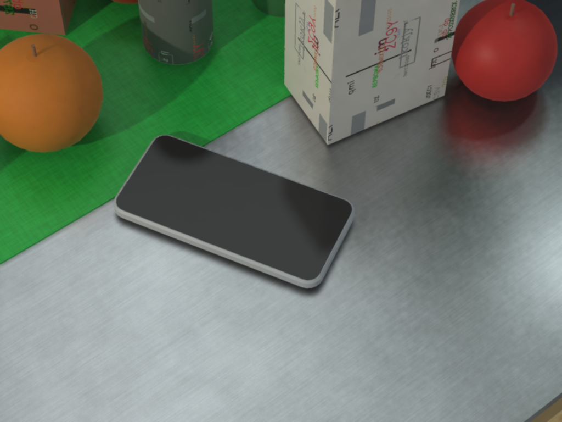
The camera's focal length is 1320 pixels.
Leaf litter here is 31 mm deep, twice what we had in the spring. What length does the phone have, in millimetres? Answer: 153
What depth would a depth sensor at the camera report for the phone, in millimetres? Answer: 890
